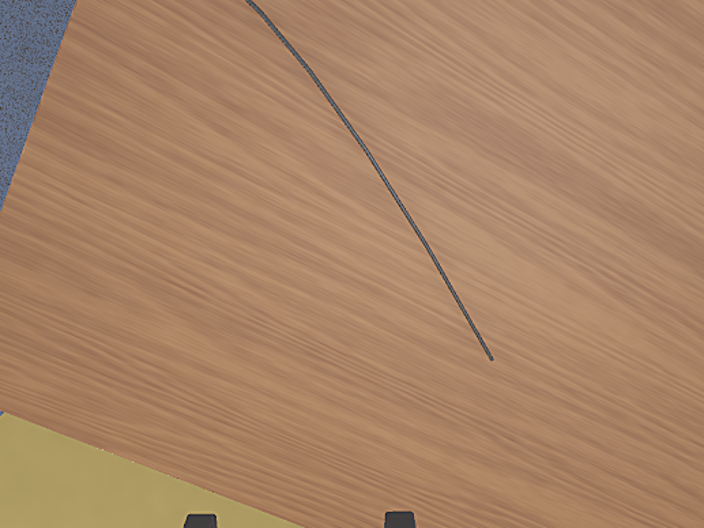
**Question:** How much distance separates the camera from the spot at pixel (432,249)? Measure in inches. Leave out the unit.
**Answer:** 15

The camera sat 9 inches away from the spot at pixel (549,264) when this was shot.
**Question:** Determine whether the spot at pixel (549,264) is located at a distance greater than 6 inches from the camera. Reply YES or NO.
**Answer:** YES

